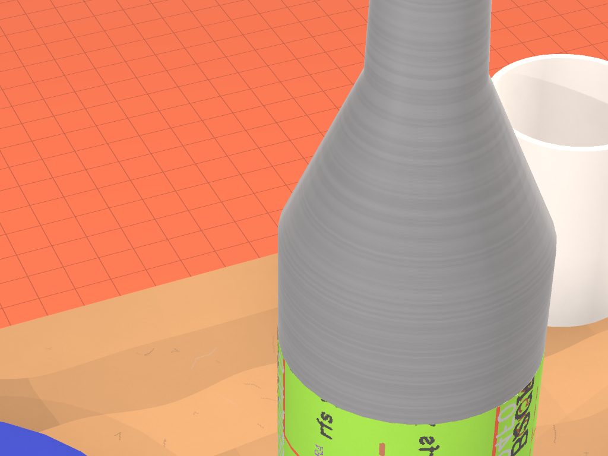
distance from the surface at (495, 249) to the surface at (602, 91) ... 30.1cm
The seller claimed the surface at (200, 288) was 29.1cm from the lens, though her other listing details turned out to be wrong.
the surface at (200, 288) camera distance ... 76.7cm
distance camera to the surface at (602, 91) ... 75.1cm
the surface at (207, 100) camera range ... 250.7cm
